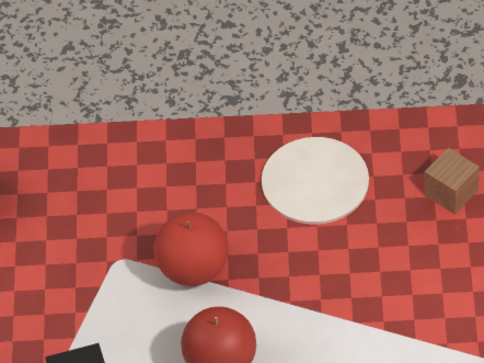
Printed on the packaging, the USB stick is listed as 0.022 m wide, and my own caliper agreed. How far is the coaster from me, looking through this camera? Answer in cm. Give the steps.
True size ≈ 10.3 cm
Endpoints: (262, 180), (368, 180)
Size in the image = 368 − 262 = 106 px
Focal length ≈ 2560 px
Distance from the camera = focal length × true size / size in the image = 2560 × 10.3 / 106 = 248.8 cm
